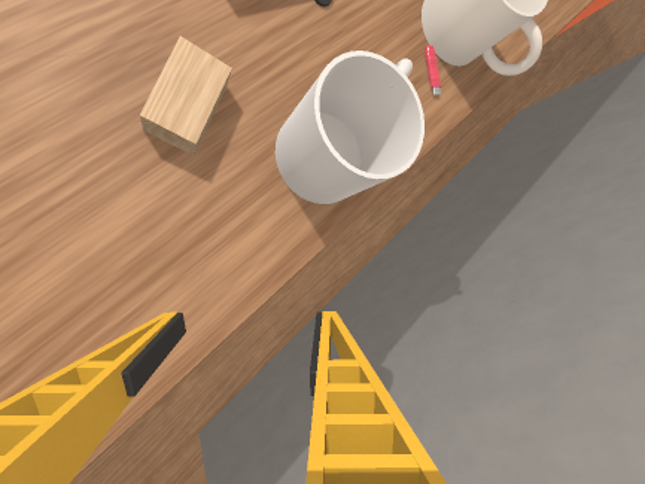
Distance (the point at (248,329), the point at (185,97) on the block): 962 millimetres
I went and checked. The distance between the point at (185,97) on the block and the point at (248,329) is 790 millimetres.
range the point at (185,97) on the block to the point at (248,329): 790 millimetres
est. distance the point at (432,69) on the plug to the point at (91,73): 232 millimetres
